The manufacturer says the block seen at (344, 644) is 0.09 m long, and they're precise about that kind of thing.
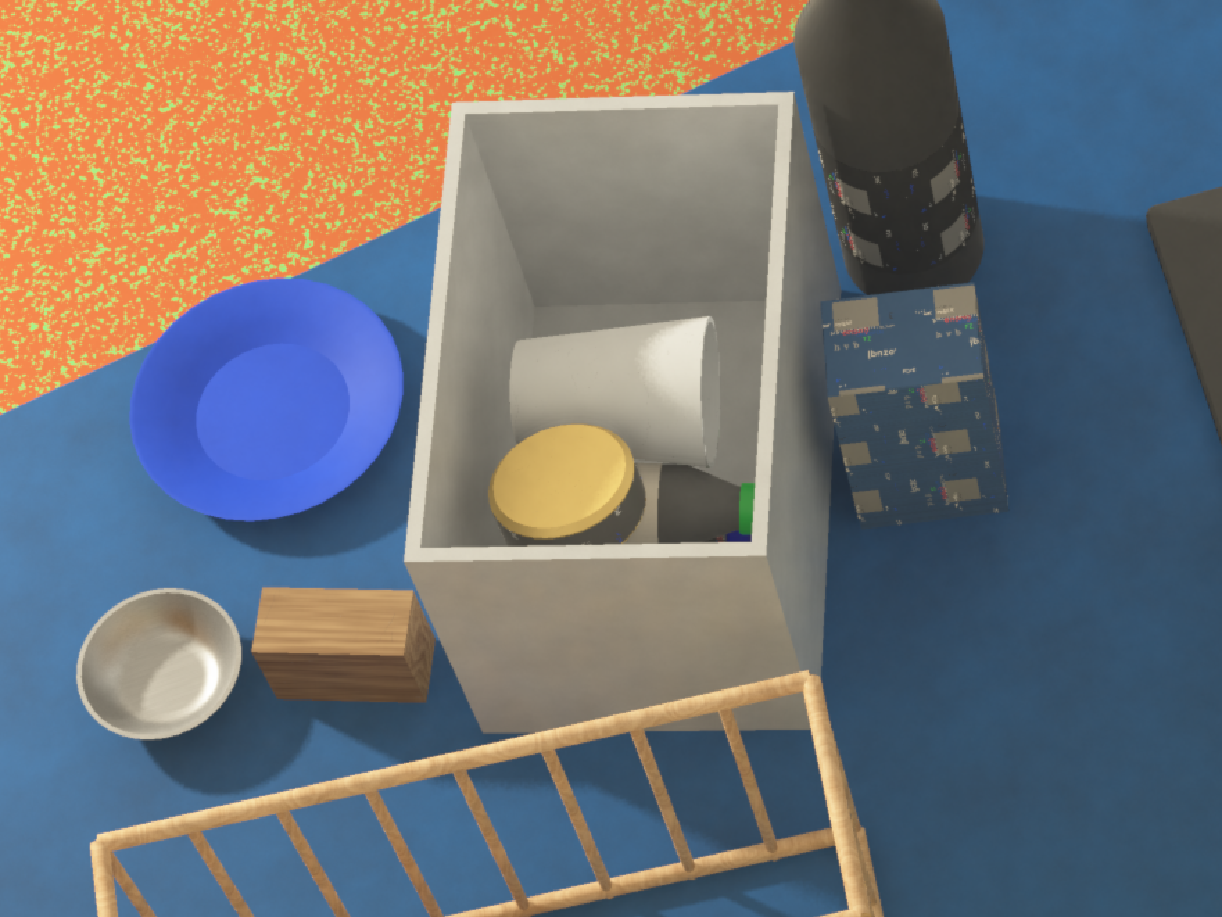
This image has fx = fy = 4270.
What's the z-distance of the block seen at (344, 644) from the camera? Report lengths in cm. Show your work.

True size = 9.0 cm (your figure)
Edge pixels: (253, 642), (433, 647)
Size in pixels = √((433 − 253)² + (647 − 642)²) = 180 px
Distance from the camera = focal length × true size ÷ size in pixels = 4270 × 9.0 ÷ 180 = 213.5 cm
